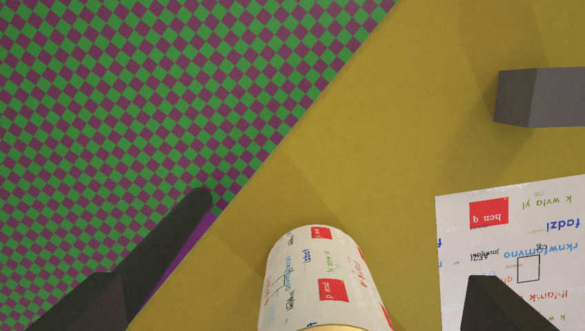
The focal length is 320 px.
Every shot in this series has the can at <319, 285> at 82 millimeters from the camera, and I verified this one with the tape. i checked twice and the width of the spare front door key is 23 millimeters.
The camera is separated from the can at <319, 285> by 82 millimeters.
